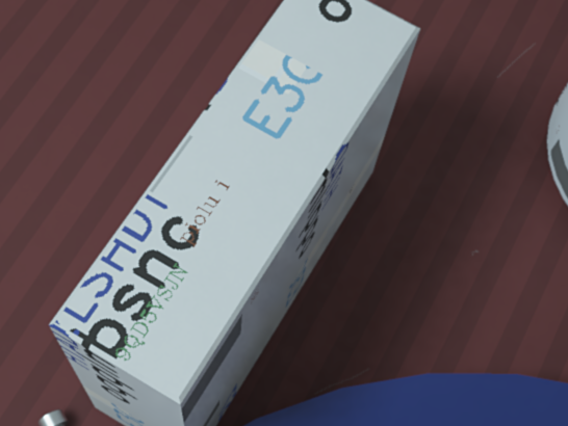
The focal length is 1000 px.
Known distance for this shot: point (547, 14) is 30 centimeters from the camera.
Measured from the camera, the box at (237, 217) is 19 centimeters away.
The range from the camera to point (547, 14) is 30 centimeters.
